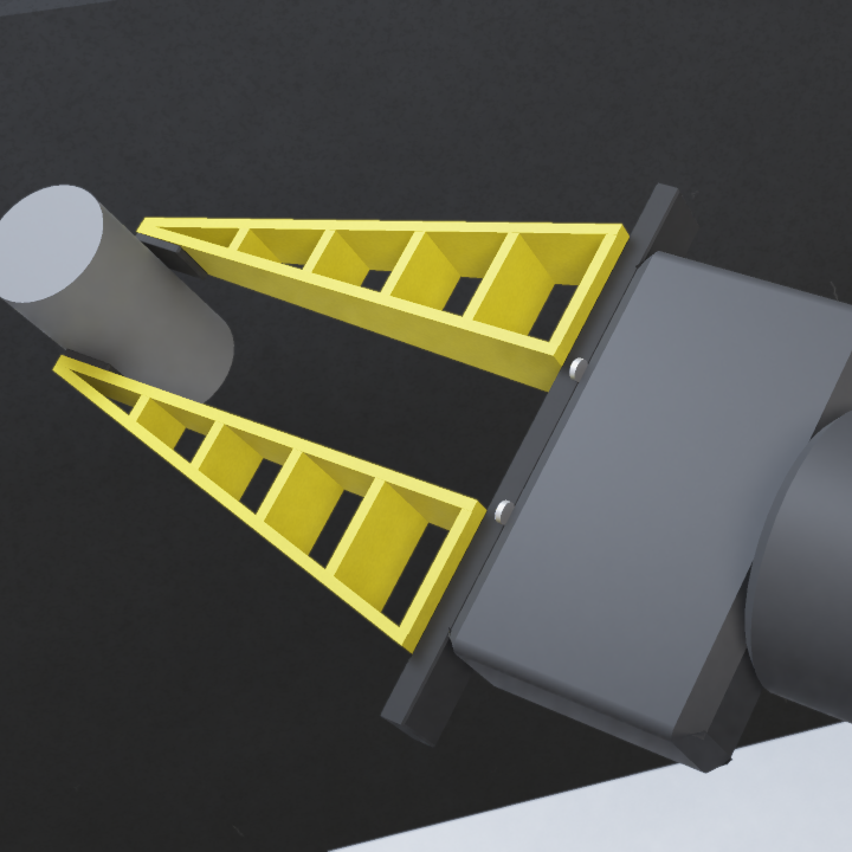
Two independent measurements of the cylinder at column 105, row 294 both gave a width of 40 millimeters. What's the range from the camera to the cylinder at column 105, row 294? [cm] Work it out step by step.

Physical size ≈ 4.0 cm, as given
Endpoints: (69, 348), (153, 255)
Size in the image = sqrt((153 - 69)^2 + (348 - 255)^2) = 125 px
Focal length ≈ 1920 px
Depth = focal length * physical size / size in the image = 1920 * 4.0 / 125 = 61.4 cm
